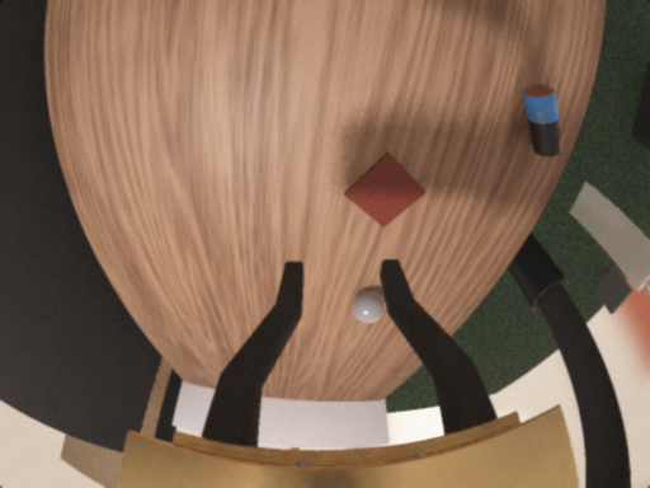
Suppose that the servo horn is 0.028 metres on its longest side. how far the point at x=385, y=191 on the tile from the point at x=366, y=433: 0.699 metres
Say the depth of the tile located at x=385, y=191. 0.218 metres
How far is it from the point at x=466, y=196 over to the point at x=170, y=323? 0.484 metres
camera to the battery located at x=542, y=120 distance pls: 0.14 metres
